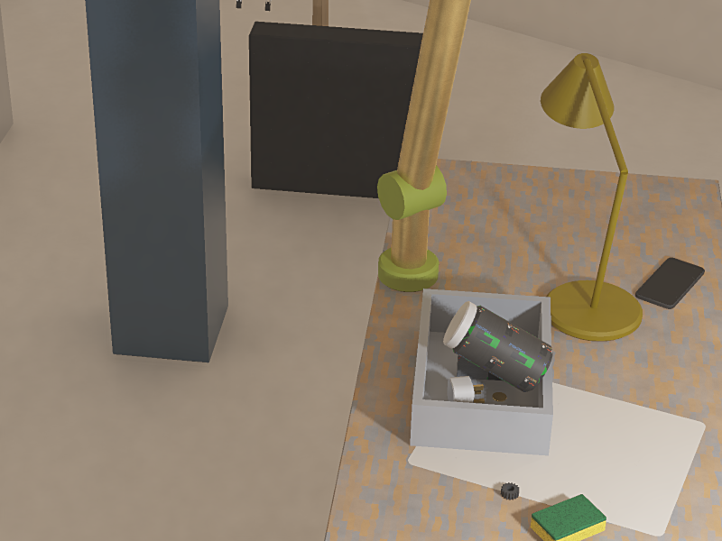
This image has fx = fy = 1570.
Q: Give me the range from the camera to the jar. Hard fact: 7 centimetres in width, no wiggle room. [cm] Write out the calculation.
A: Actual size ~ 7.0 cm, as given
Opposite edges: (485, 370), (511, 324)
Apparent size = sqrt((511 - 485)**2 + (370 - 324)**2) = 53 px
Depth = focal length * actual size / apparent size = 1570 * 7.0 / 53 = 207.4 cm
